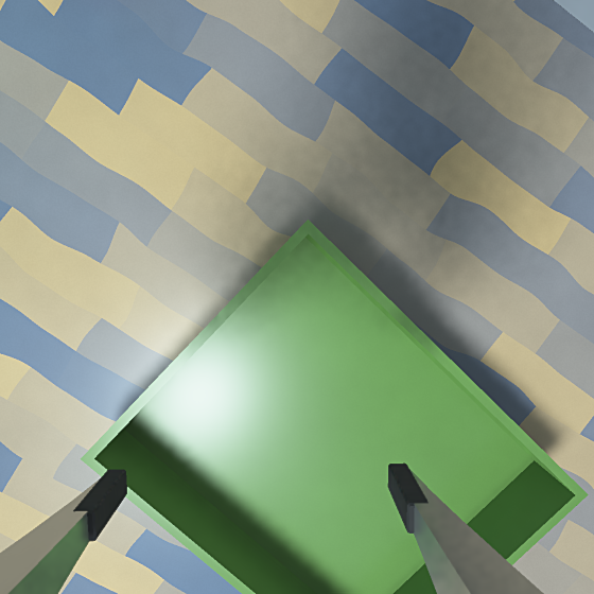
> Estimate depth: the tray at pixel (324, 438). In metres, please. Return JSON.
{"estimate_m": 0.224}
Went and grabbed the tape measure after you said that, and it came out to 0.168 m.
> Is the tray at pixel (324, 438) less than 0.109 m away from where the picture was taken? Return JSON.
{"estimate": false}
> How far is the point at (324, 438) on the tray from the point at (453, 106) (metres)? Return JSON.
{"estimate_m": 0.145}
